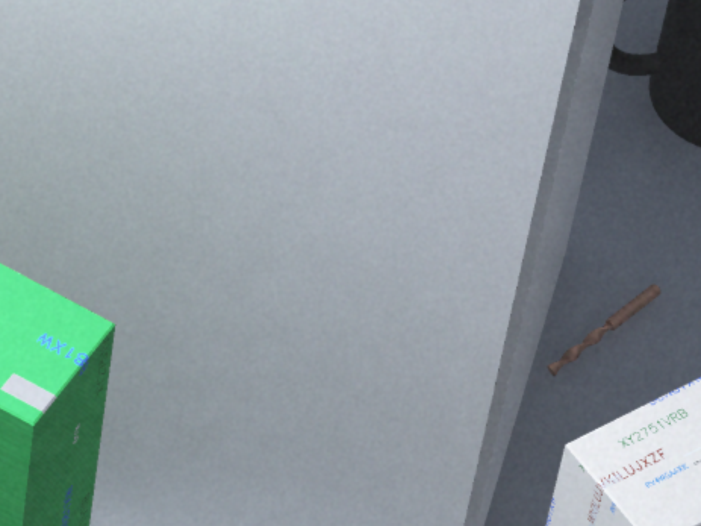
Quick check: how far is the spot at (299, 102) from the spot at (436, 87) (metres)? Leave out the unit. 0.06
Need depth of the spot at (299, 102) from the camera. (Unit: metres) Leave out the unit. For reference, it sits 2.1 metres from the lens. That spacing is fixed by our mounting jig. 2.1
